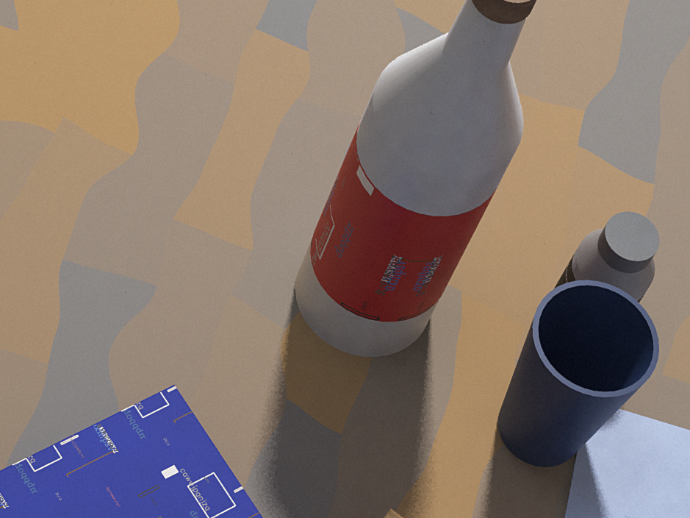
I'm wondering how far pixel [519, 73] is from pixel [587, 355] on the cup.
I get 0.22m.
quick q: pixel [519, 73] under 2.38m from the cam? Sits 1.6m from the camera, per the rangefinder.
Yes
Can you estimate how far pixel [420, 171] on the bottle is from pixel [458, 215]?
0.04m
